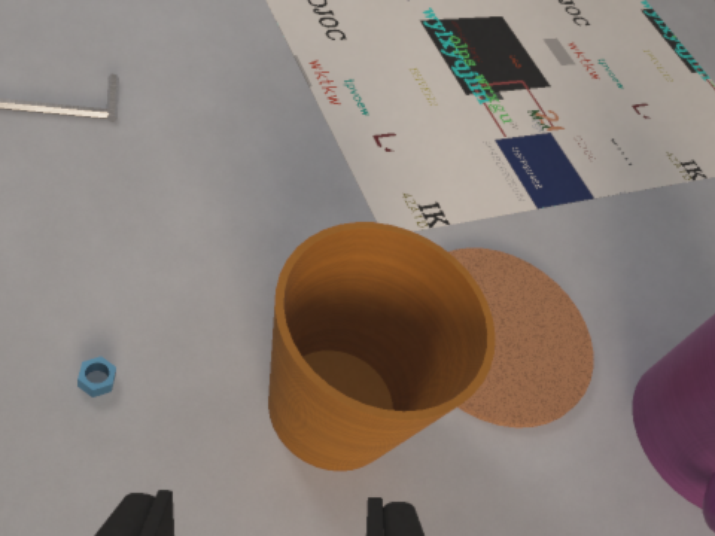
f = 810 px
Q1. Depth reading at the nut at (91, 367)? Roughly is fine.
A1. about 12 in

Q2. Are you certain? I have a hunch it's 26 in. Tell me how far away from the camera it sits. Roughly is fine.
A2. about 12 in

